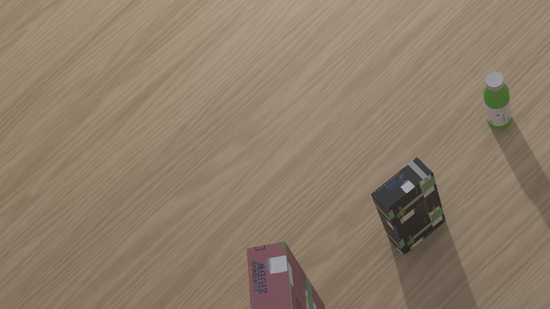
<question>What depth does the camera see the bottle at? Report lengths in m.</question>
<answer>Close to 1.76m.</answer>
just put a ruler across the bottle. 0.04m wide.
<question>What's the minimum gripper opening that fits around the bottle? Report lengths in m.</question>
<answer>0.04m</answer>
